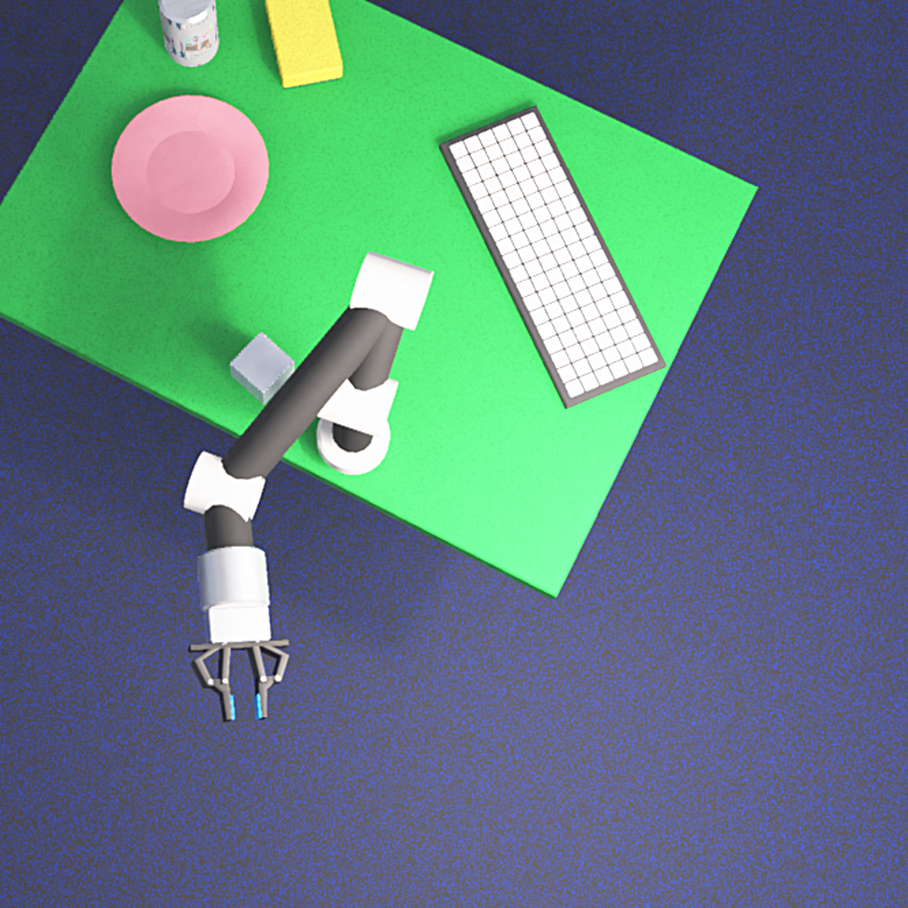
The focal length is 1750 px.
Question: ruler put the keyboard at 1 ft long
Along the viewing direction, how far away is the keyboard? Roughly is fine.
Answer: Approximately 6 ft.

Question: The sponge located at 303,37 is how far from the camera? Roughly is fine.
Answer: Approximately 6 ft.

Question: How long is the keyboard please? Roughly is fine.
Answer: 1 ft.

